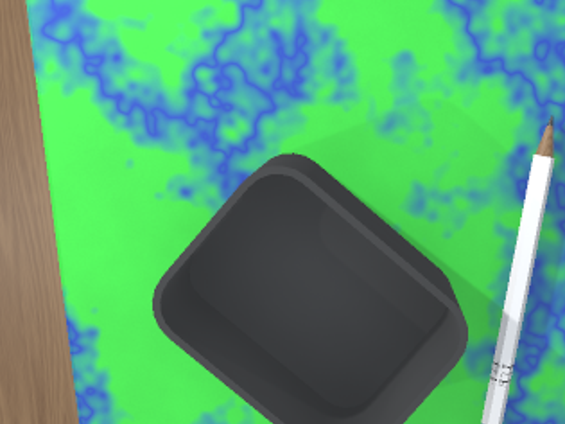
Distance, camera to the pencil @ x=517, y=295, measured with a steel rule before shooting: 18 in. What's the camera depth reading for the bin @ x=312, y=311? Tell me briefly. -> The depth is 18.6 in.
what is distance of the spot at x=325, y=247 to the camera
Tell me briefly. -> 18.4 in from the camera.
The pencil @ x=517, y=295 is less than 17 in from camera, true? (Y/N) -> N.
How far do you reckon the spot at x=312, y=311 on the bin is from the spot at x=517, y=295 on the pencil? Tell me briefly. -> It comes to 3.7 in.
